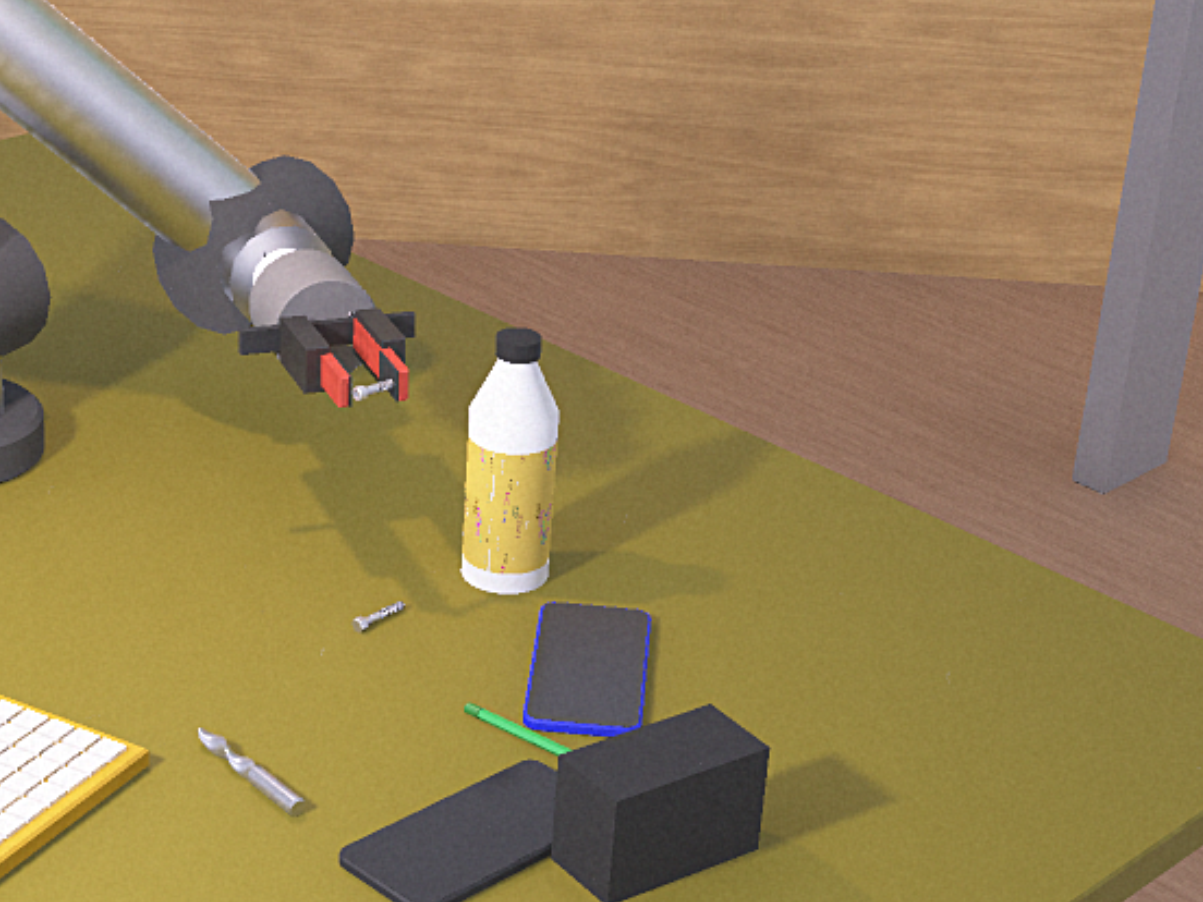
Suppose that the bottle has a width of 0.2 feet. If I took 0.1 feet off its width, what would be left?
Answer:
0.1 feet
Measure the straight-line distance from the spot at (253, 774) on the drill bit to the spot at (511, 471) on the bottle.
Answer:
1 foot
